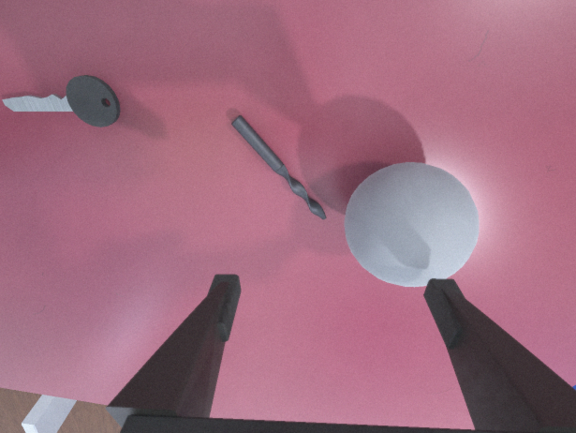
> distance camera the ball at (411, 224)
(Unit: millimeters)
102mm.
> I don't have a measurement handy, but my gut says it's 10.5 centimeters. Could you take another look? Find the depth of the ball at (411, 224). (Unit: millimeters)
102mm.
